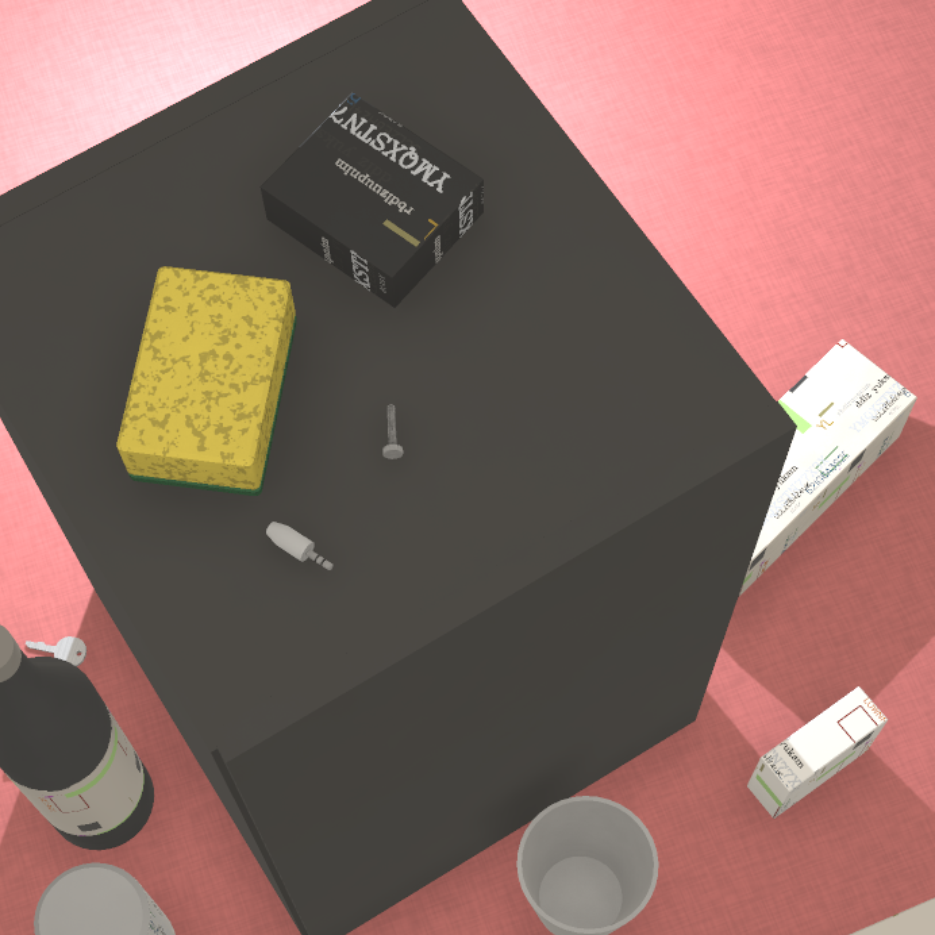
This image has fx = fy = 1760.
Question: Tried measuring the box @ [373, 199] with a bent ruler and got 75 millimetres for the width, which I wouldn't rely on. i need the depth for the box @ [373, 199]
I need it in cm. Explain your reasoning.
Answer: Real span ≈ 8.7 cm
Endpoints: (301, 147), (447, 249)
Apparent span = √((447 − 301)² + (249 − 147)²) = 178 px
Distance = focal length × real span ÷ apparent span = 1760 × 8.7 ÷ 178 = 86.0 cm
